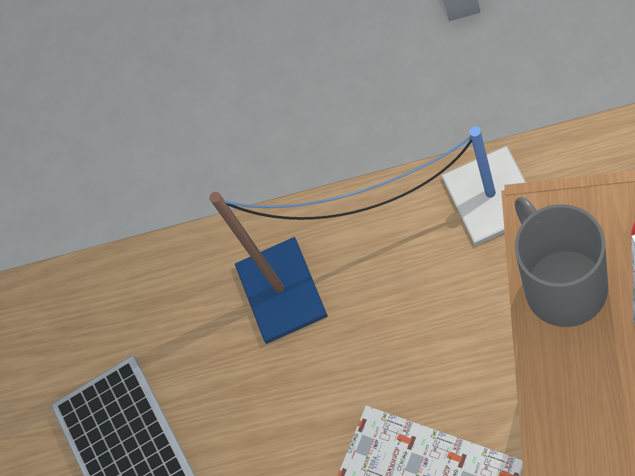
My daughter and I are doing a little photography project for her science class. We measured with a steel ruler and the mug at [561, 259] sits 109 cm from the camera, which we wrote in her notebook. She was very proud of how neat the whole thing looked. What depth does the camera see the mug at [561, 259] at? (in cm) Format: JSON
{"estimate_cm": 109}
